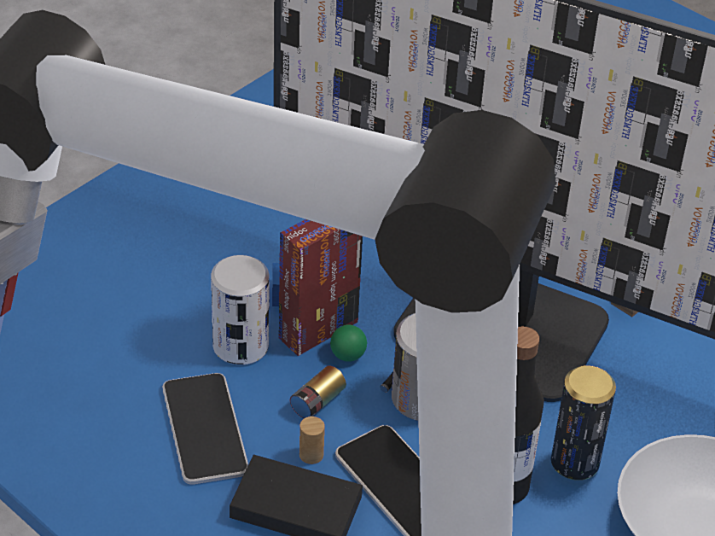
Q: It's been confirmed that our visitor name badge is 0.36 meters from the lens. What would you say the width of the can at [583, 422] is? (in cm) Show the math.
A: Depth ~ 183.0 cm
Opposite edges: (558, 418), (606, 427)
Size in the image = sqrt((606 - 558)**2 + (427 - 418)**2) = 49 px
Focal length ~ 1730 px
True size = depth * size in the image / focal length = 183.0 * 49 / 1730 = 5.2 cm
